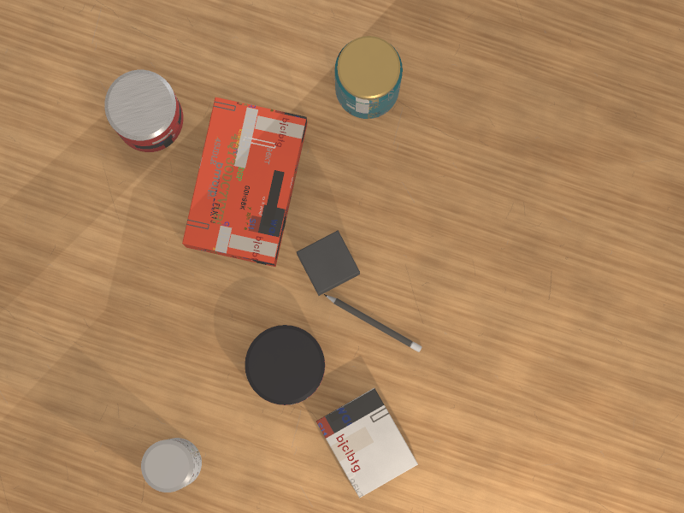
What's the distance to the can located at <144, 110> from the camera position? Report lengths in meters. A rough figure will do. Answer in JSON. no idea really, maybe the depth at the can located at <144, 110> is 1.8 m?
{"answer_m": 2.2}
